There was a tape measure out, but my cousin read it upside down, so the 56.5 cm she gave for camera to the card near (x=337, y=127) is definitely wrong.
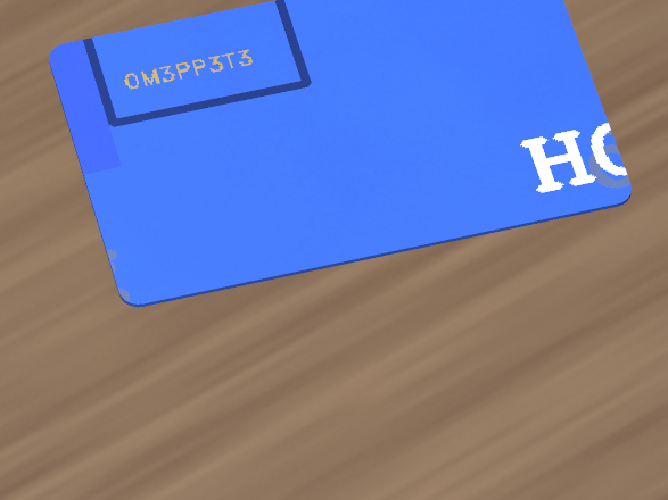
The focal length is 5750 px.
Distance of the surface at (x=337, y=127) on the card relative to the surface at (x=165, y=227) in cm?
approximately 3.5 cm
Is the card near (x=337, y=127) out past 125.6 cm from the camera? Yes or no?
no
